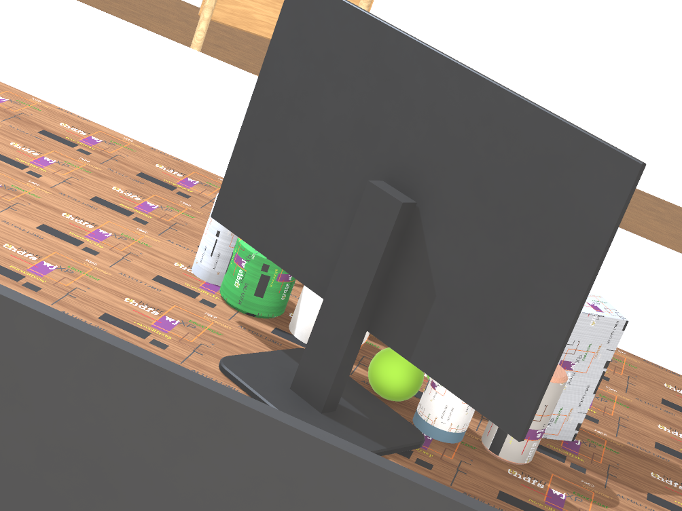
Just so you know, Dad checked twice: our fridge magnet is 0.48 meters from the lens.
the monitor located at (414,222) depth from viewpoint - 1.63 meters
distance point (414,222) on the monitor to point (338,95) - 0.18 meters
